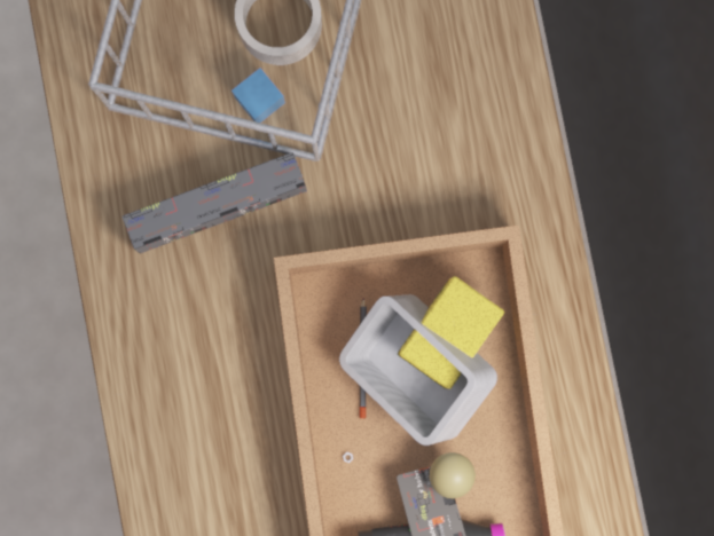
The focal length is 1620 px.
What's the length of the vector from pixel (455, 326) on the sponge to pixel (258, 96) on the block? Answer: 33 centimeters
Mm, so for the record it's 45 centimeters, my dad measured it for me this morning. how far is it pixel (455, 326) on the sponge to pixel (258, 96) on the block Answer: 45 centimeters
